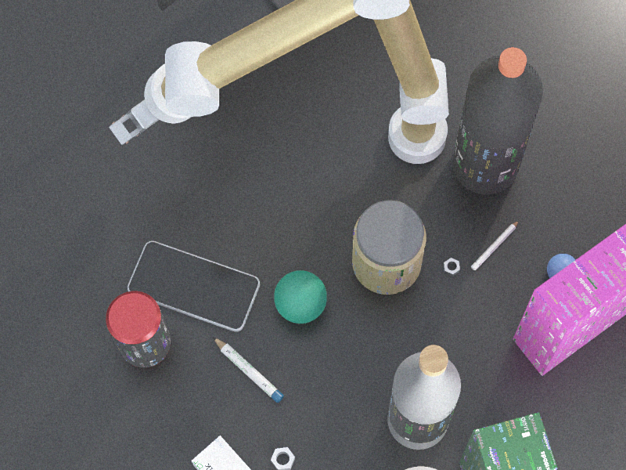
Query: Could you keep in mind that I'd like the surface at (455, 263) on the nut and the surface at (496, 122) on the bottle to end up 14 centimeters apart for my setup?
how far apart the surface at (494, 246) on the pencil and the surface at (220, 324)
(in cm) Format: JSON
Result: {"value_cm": 37}
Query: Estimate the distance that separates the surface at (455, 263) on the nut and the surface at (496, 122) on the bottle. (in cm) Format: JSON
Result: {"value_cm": 25}
